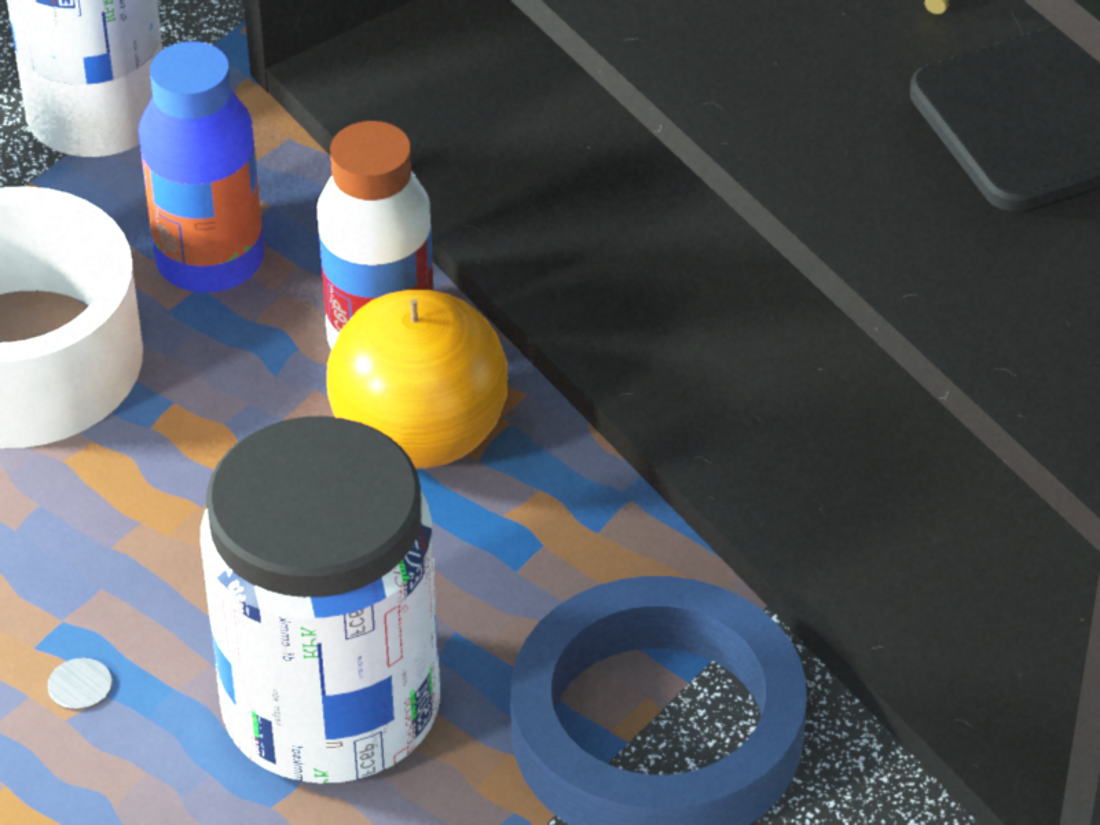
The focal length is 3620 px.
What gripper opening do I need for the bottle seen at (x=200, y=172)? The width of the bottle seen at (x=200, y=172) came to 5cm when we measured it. 5cm
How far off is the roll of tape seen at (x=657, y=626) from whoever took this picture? approx. 153cm
